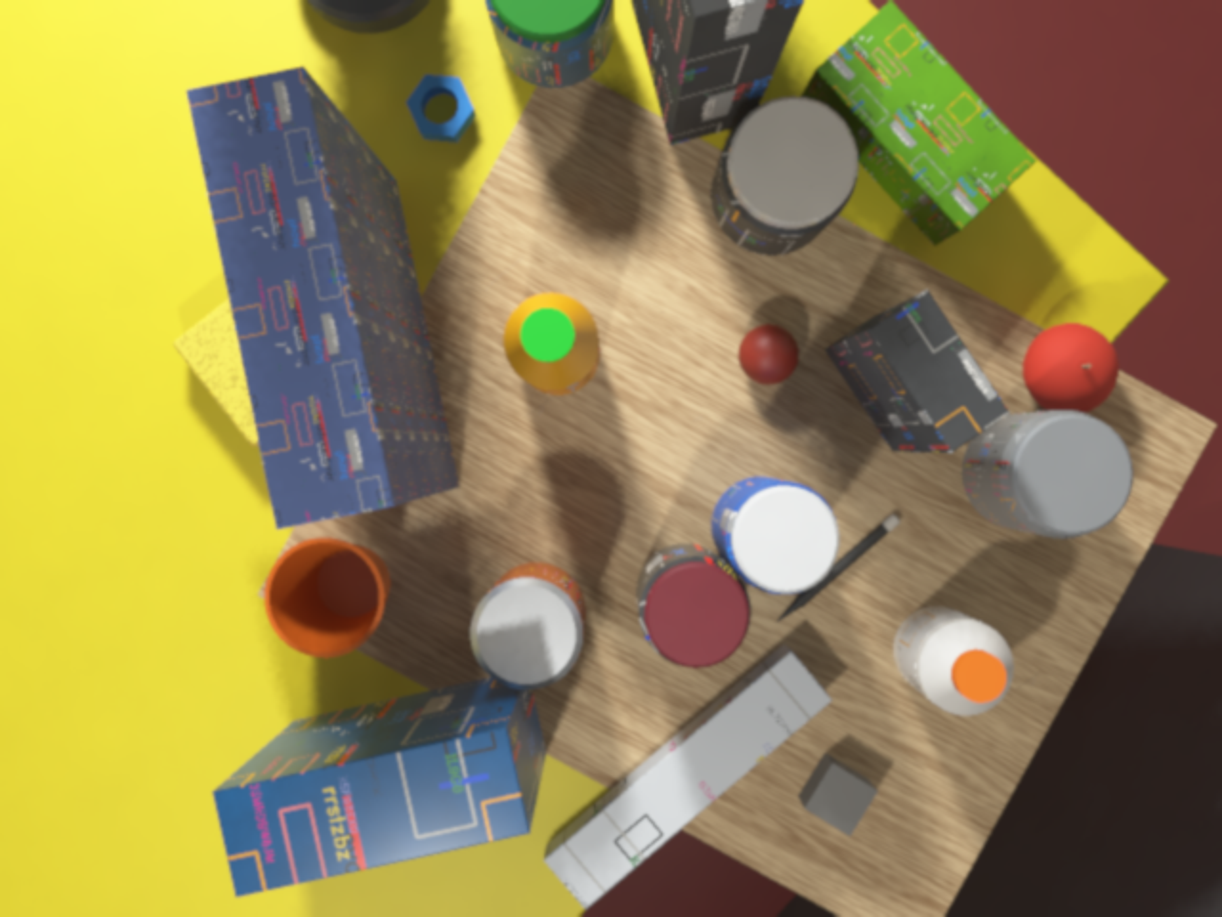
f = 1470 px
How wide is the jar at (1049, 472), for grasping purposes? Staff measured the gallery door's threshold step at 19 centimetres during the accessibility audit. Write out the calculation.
Distance from the camera ≈ 86.5 cm
Opposite edges: (1048, 411), (1048, 535)
Apparent size = 535 - 411 = 124 px
True size = distance from the camera * apparent size / focal length = 86.5 * 124 / 1470 = 7.3 cm
